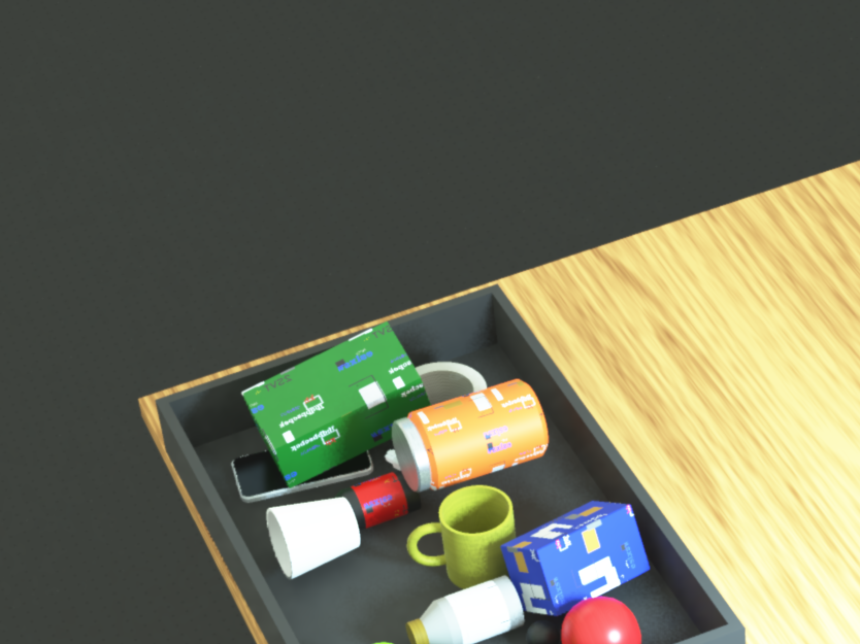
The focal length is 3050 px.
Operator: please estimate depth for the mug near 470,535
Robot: Depth: 9.9 feet.
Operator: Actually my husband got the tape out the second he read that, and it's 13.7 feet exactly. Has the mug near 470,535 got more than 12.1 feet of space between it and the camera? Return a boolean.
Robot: true
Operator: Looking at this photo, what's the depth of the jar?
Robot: 14 feet from the camera.
